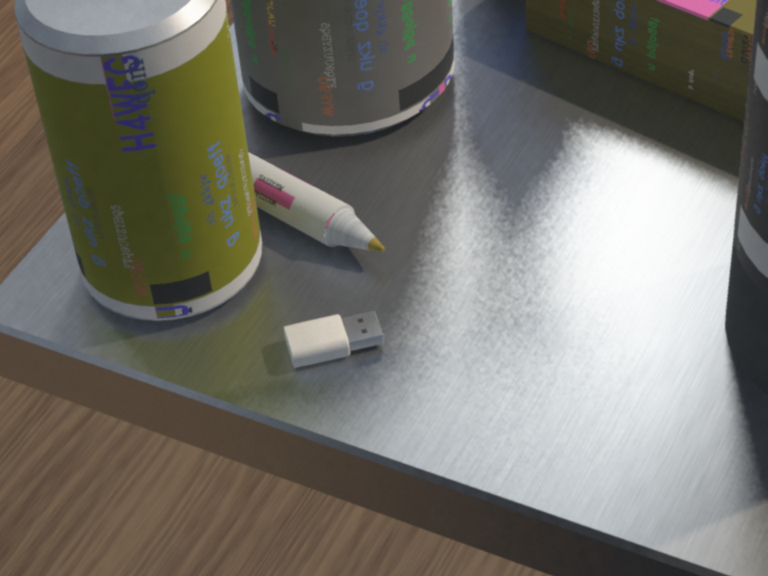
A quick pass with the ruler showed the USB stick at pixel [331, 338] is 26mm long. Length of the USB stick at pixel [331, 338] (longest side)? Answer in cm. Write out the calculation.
Physical span ≈ 2.6 cm (from the question)
So the length is 2.6 cm.
